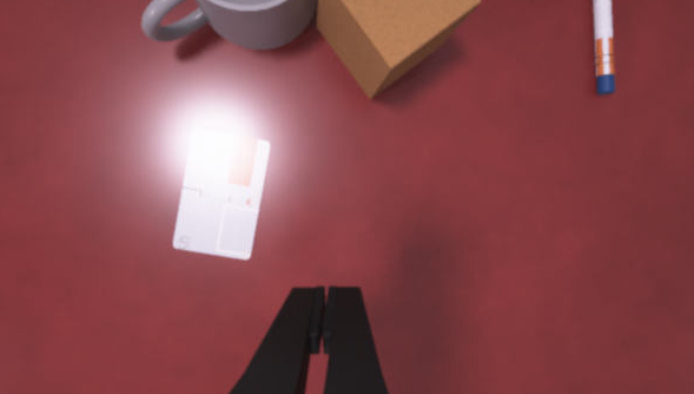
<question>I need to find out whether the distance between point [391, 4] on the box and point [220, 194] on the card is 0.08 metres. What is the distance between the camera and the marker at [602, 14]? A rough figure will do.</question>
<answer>Depth: 0.38 metres.</answer>
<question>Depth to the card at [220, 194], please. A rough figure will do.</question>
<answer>About 0.37 metres from the camera.</answer>
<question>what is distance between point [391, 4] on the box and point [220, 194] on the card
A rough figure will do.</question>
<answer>The distance is about 0.18 metres.</answer>
